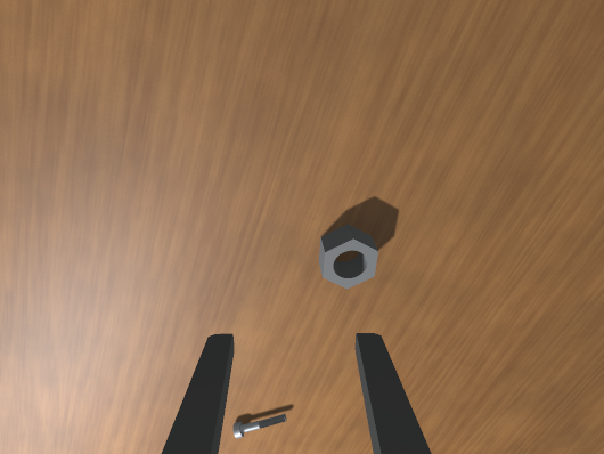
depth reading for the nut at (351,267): 27 centimeters
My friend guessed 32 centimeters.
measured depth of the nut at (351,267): 27 centimeters
